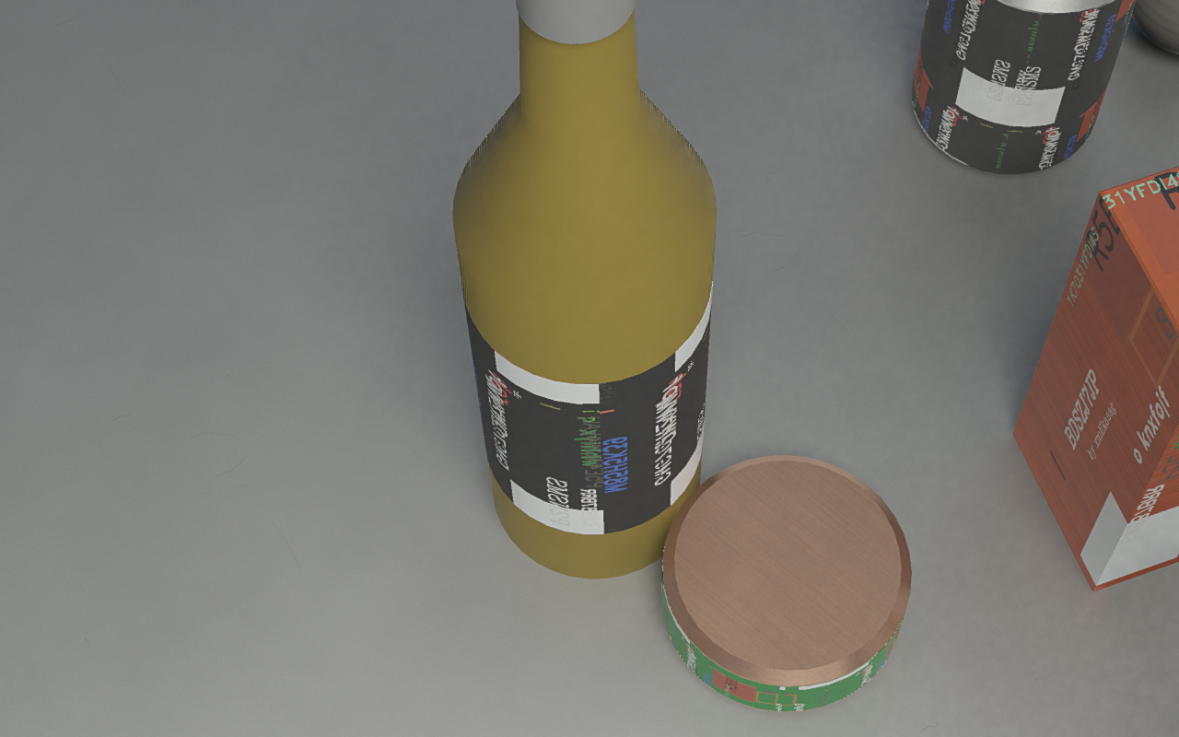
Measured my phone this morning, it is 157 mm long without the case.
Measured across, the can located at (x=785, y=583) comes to 84 mm.
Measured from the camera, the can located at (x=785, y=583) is 708 mm away.
